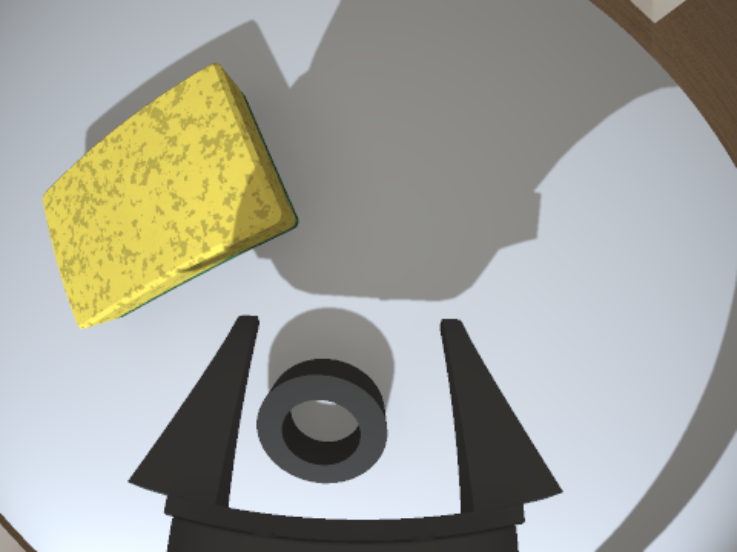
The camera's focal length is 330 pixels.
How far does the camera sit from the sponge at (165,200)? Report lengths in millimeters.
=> 99
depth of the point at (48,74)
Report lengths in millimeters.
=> 119
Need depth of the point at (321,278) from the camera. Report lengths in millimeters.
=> 135
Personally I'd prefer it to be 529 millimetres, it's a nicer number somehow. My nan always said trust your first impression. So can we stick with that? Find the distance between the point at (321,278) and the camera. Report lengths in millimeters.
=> 135
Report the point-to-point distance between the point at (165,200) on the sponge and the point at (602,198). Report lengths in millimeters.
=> 192
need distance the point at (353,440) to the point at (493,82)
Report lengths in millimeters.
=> 174
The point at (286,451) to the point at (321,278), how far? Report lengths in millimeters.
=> 75
